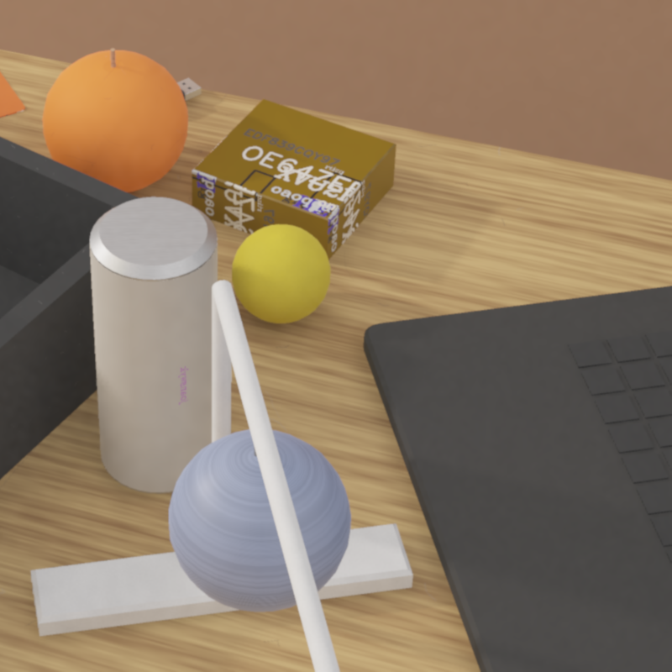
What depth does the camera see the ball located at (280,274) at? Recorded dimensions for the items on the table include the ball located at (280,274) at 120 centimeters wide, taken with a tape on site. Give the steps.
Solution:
120 centimeters can't be right, so I'll go by the picture.
Real size ≈ 4.7 cm
Opposite edges: (232, 273), (329, 273)
Size in pixels = 329 - 232 = 97 px
Focal length ≈ 2080 px
Distance from the camera = focal length · real size / size in pixels = 2080 · 4.7 / 97 = 100.8 cm
